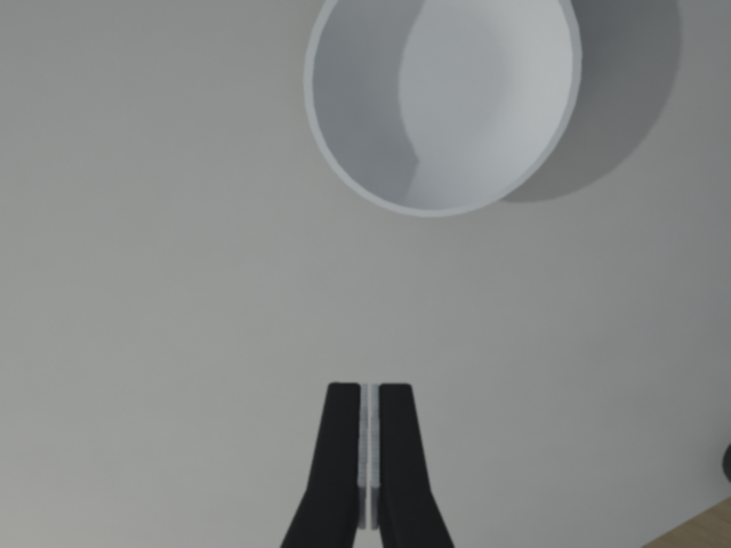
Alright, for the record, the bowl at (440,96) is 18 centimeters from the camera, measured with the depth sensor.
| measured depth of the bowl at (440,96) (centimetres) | 18 |
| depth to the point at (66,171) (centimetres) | 20.3 |
